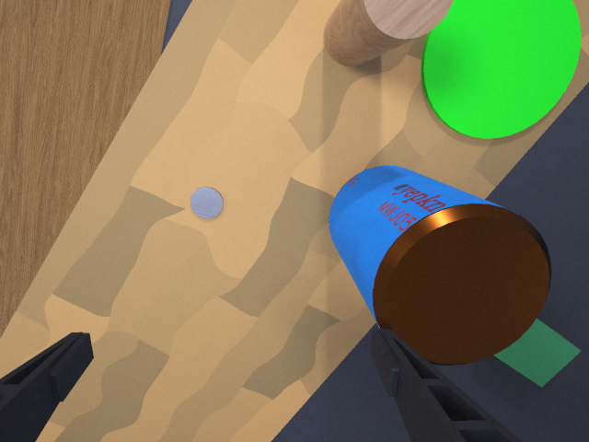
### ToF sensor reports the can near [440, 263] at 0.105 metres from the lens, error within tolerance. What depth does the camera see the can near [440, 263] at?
0.105 metres, as you mentioned.

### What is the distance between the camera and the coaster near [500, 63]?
The camera is 0.166 metres from the coaster near [500, 63].

